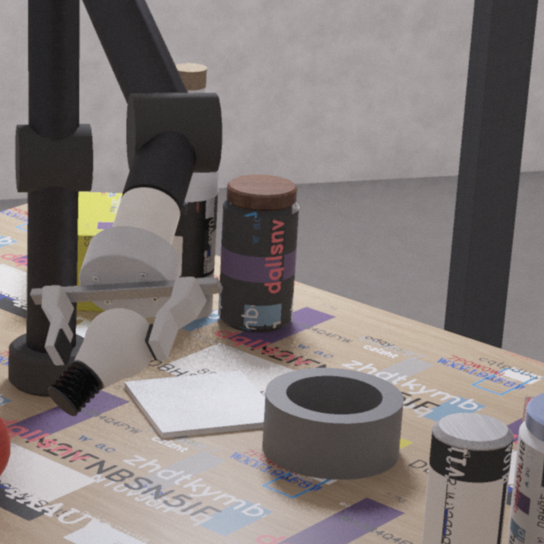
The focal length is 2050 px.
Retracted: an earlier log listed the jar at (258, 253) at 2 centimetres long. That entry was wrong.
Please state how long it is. roughly 14 centimetres
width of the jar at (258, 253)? roughly 7 centimetres
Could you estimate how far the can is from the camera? roughly 136 centimetres
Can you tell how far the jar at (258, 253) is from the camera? roughly 183 centimetres
